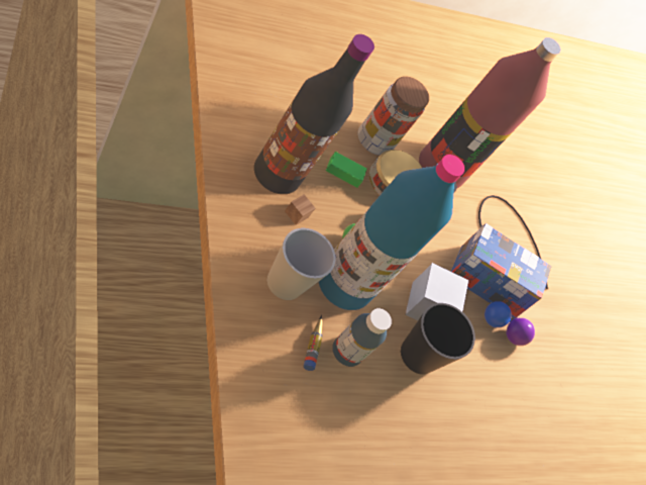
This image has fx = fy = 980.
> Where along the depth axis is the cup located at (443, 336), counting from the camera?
around 139.3 centimeters
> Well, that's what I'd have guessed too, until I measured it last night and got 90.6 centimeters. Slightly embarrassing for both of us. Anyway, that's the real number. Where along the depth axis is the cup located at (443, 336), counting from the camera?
90.6 centimeters
